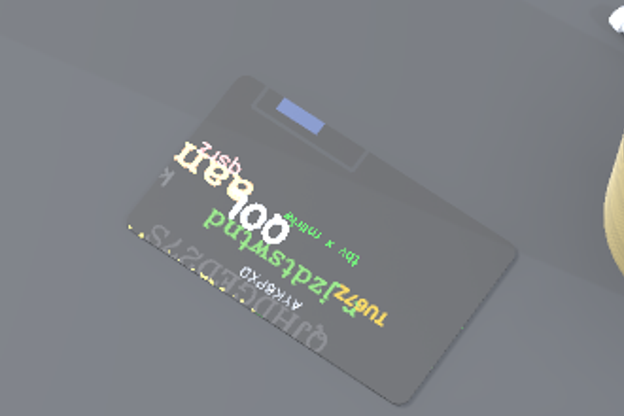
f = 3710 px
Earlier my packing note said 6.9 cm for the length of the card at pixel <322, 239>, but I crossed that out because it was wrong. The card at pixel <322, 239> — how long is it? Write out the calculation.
Depth: about 94.5 cm
Edges: (183, 146), (461, 329)
Size in the image = sqrt((461 - 183)^2 + (329 - 146)^2) = 333 px
True size = depth * size in the image / focal length = 94.5 * 333 / 3710 = 8.5 cm
